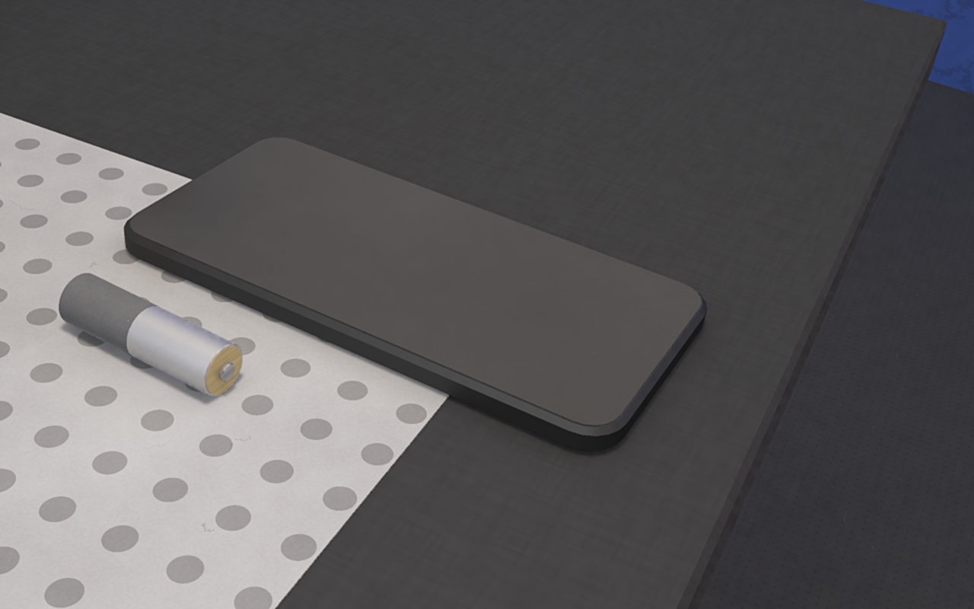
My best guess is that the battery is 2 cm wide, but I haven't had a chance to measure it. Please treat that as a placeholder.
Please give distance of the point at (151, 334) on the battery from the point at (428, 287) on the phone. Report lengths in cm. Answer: Just about 7.6 cm.
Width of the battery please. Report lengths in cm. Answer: Looks like 1.4 cm.
